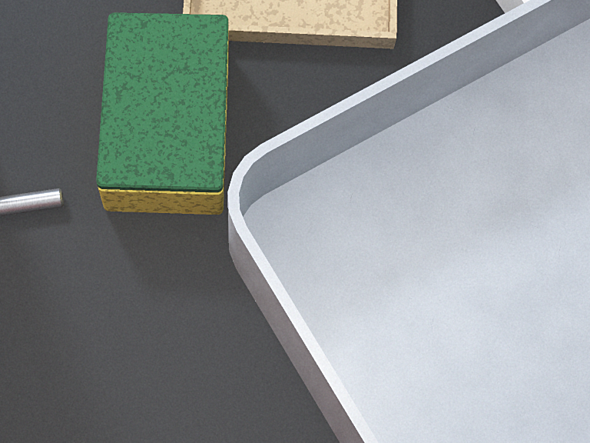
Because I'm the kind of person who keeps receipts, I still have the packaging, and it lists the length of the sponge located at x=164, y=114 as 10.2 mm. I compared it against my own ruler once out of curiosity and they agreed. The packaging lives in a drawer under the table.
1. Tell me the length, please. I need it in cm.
That 10.2 mm doesn't fit this picture. I'd estimate 10.2 cm.
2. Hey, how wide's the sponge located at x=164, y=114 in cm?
6.3 cm
